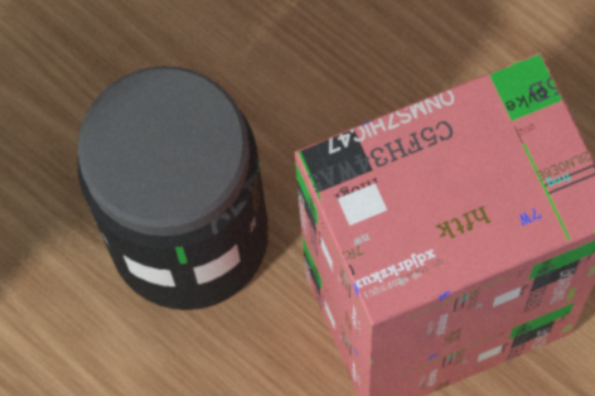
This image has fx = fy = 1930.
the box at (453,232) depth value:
64.9 cm
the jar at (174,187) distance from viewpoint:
70.4 cm
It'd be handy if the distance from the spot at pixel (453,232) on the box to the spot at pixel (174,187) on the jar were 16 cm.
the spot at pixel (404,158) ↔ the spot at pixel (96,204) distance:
12.9 cm
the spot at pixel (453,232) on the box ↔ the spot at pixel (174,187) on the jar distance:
11.3 cm
